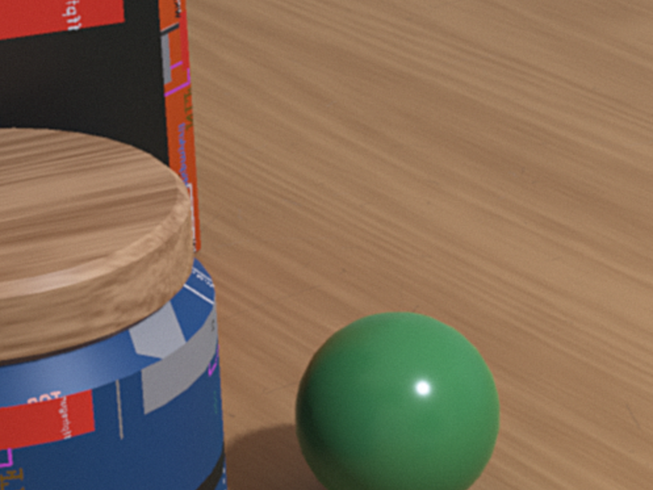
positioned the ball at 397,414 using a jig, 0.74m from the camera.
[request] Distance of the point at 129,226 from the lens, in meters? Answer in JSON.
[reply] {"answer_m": 0.633}
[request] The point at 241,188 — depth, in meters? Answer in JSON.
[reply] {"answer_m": 1.005}
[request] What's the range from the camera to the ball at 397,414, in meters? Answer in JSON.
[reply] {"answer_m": 0.74}
